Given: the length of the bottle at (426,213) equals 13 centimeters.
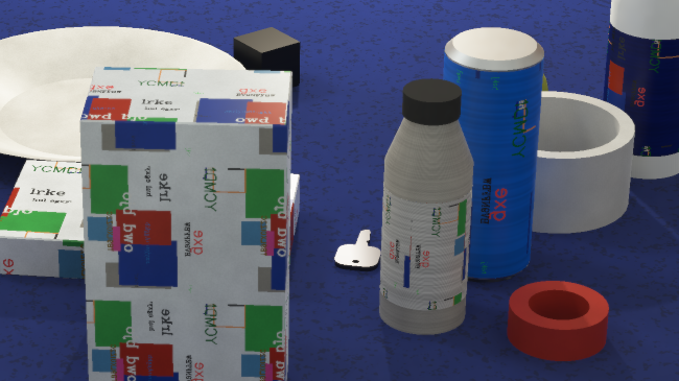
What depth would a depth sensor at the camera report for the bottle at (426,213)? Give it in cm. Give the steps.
Actual size ~ 13.0 cm (given)
Opposite edges: (420, 334), (433, 79)
Size in the image = sqrt((433 - 420)**2 + (334 - 79)**2) = 255 px
Focal length ~ 2220 px
Distance = focal length * actual size / size in the image = 2220 * 13.0 / 255 = 113.2 cm
